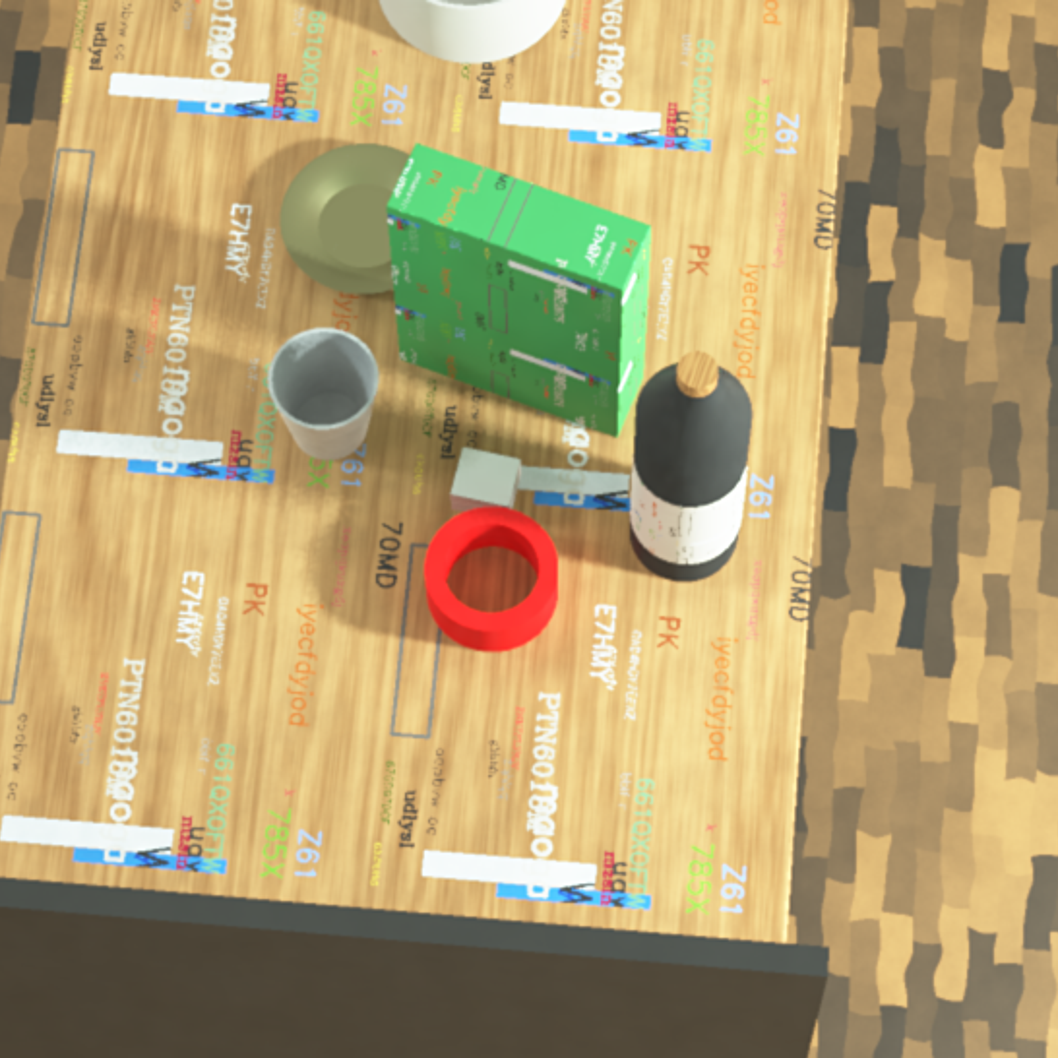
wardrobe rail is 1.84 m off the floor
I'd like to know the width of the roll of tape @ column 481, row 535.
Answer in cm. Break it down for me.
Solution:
Distance from the camera: about 299.1 cm
Edge pixels: (425, 579), (557, 579)
Span in the image = 557 - 425 = 132 px
Focal length: about 3790 px
Physical span = distance from the camera * span in the image / focal length = 299.1 * 132 / 3790 = 10.4 cm
